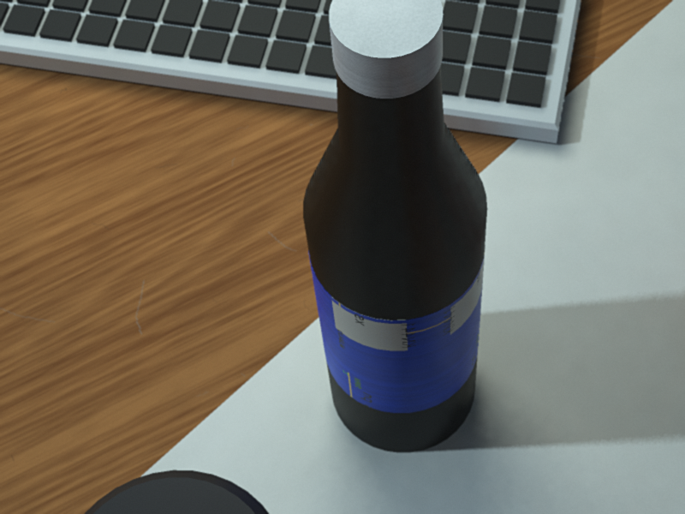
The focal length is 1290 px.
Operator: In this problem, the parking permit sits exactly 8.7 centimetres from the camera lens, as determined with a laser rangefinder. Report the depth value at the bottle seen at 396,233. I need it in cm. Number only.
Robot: 39
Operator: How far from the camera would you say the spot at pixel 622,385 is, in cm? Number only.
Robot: 53.1
